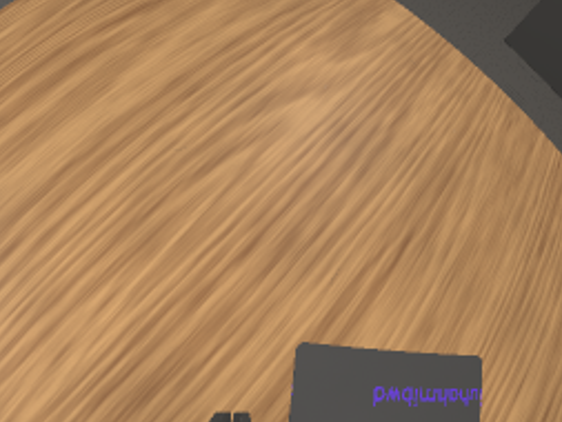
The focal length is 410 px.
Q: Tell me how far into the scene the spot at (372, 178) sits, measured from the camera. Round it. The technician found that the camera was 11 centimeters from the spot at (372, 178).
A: Measured from the camera, the spot at (372, 178) is 11 centimeters away.
